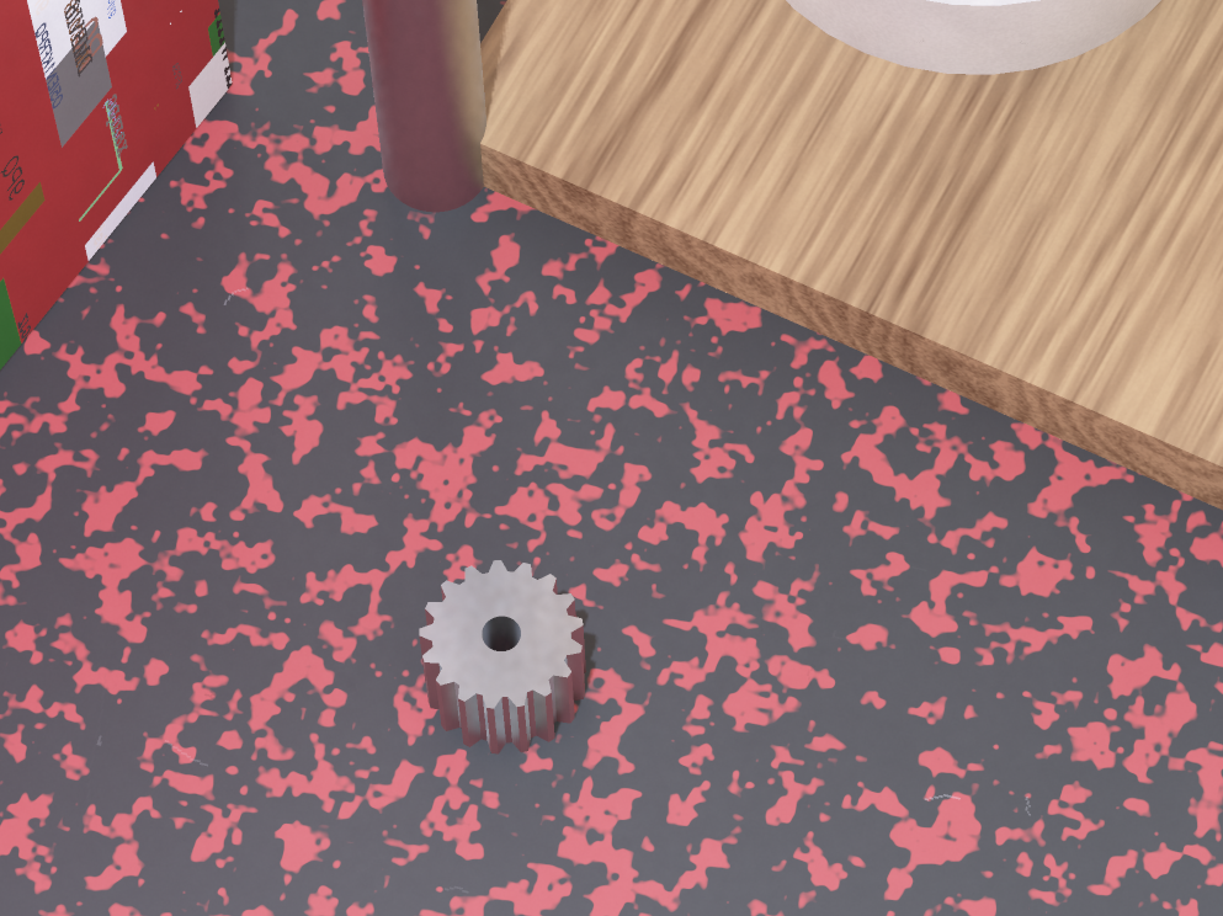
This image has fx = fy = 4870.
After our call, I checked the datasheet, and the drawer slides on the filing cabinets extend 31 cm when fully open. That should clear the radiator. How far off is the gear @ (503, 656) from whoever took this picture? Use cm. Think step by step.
Real size ≈ 2.9 cm
Edge pixels: (423, 661), (584, 651)
Apparent size = sqrt((584 - 423)^2 + (661 - 651)^2) = 161 px
Distance from the camera = focal length * real size / apparent size = 4870 * 2.9 / 161 = 87.7 cm
